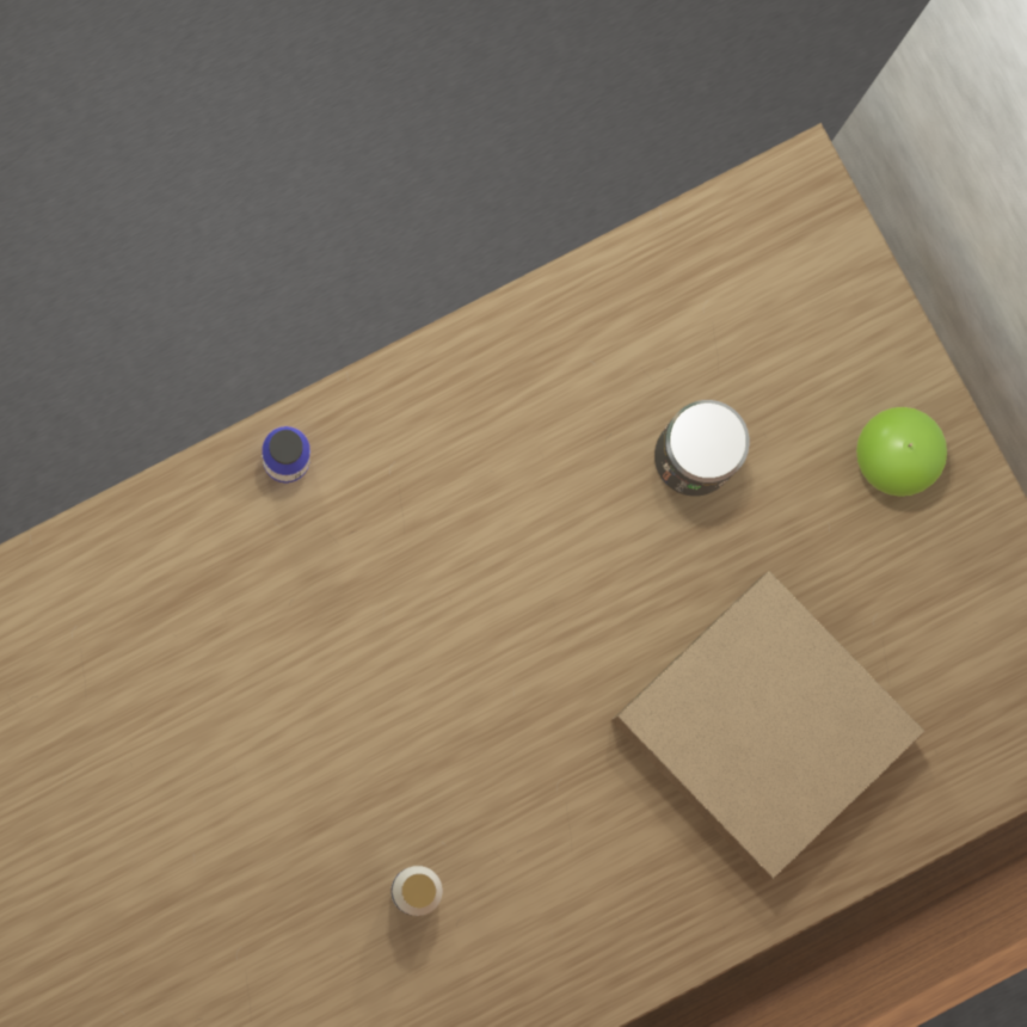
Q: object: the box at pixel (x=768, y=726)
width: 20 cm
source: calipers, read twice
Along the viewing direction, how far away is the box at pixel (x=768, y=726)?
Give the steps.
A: Actual size = 20.0 cm (from the question)
Opposite edges: (689, 645), (846, 807)
Apparent size = √((846 - 689)² + (807 - 645)²) = 226 px
Focal length ≈ 3380 px
Distance from the camera = focal length · actual size / apparent size = 3380 · 20.0 / 226 = 299.1 cm
